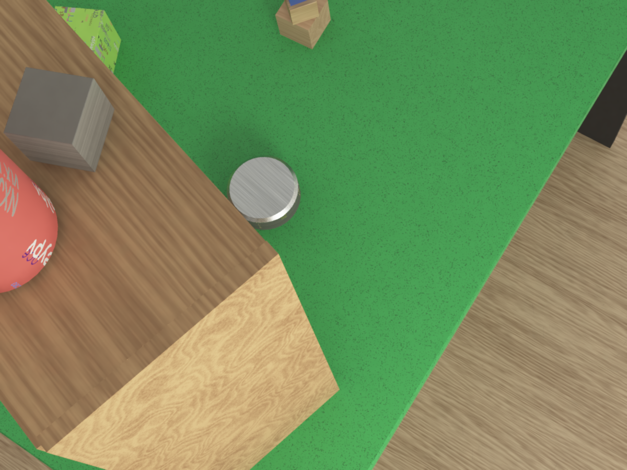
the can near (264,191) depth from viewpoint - 116 centimeters
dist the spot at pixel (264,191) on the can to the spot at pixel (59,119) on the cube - 56 centimeters
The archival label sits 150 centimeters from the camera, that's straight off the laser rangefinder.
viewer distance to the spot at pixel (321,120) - 122 centimeters
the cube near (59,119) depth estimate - 61 centimeters
